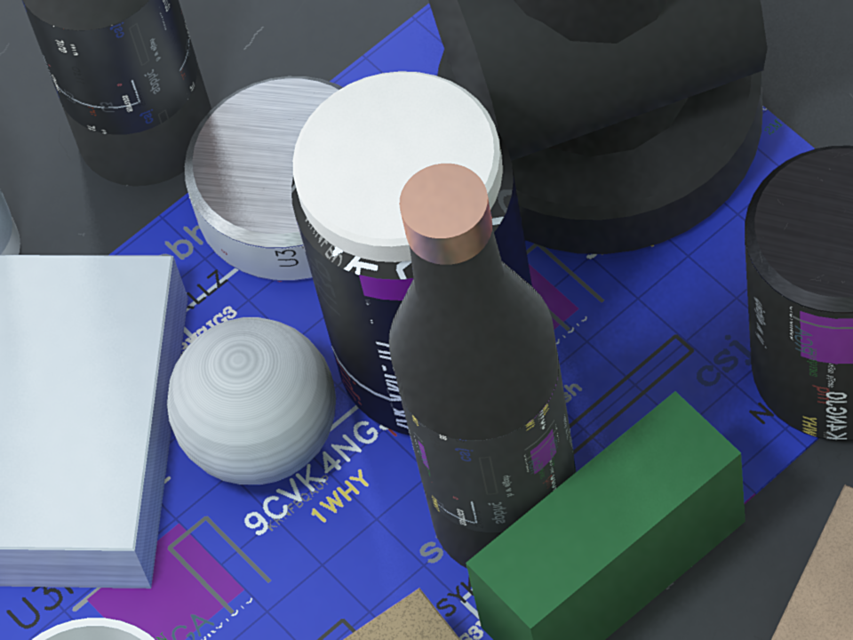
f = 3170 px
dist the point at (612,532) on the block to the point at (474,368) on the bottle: 10.8 centimeters
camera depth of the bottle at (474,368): 112.1 centimeters
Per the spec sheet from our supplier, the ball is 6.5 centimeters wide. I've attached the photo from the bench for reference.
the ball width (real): 6.5 centimeters
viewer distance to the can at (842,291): 117.3 centimeters
